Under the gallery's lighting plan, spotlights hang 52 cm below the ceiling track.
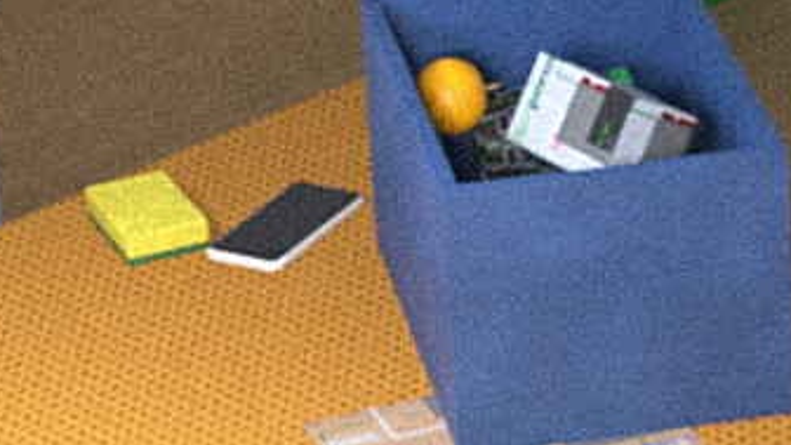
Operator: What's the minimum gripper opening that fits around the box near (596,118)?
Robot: 7 cm
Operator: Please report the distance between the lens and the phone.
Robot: 422 cm
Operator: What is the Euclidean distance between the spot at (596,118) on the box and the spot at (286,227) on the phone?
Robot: 40 cm
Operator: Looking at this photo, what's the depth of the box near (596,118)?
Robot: 392 cm
